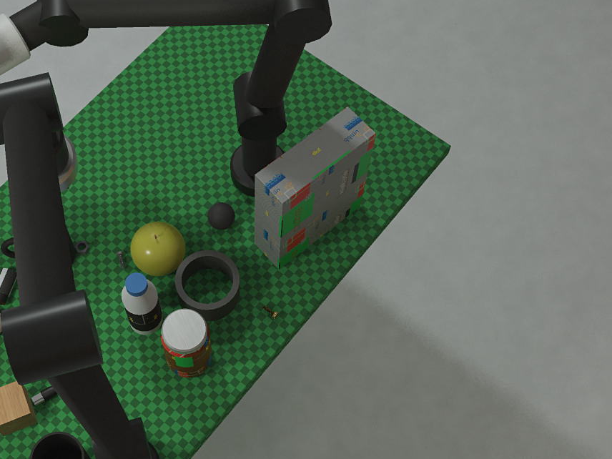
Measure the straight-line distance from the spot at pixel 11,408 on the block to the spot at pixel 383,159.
69 centimeters
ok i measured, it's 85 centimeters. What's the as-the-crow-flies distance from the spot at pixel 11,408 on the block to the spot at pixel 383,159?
85 centimeters
